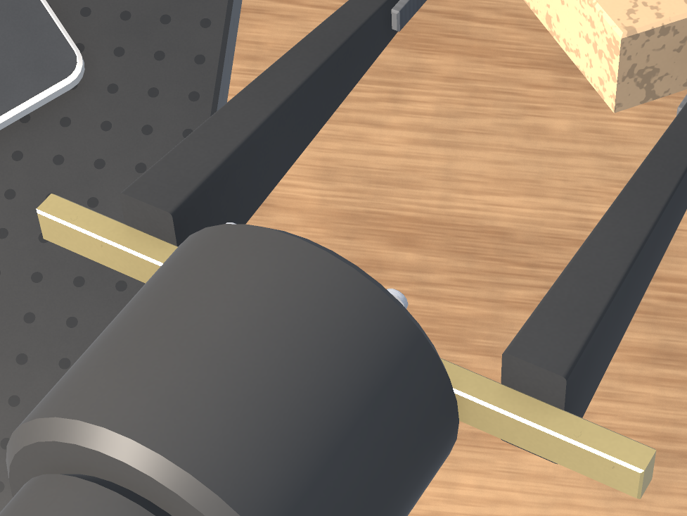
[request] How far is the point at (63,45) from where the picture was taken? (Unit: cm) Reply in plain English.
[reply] The distance from the camera to the point at (63,45) is 70.6 cm.
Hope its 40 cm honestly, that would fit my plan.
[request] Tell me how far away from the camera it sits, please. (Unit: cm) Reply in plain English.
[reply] In camera coordinates, the point at (63,45) has a depth of 70.6 cm.
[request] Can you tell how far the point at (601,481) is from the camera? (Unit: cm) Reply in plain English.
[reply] The depth of the point at (601,481) is 30.8 cm.
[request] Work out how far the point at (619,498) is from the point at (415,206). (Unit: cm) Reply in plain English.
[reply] The straight-line distance between the point at (619,498) and the point at (415,206) is 34.2 cm.
